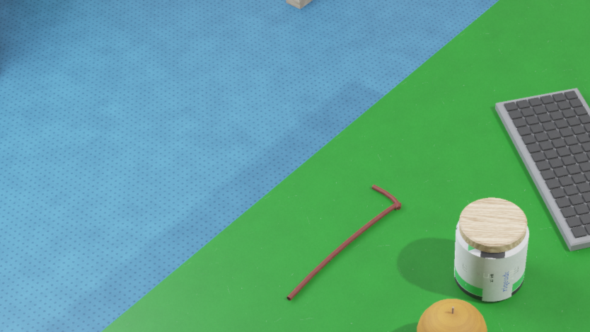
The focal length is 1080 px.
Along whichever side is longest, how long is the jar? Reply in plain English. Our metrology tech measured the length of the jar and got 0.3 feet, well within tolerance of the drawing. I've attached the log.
From what you told me, 0.3 feet.
